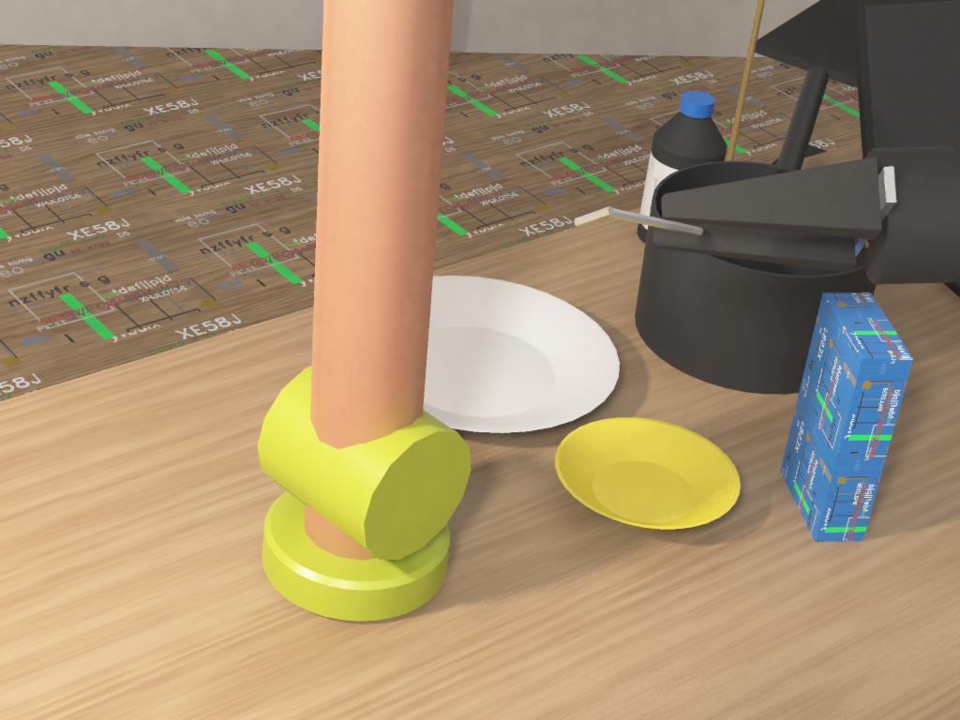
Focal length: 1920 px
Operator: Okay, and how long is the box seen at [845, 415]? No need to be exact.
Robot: roughly 19 centimetres
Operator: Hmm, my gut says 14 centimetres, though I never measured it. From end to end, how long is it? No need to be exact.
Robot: roughly 19 centimetres
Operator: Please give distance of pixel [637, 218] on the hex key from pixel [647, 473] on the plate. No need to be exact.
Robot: roughly 38 centimetres
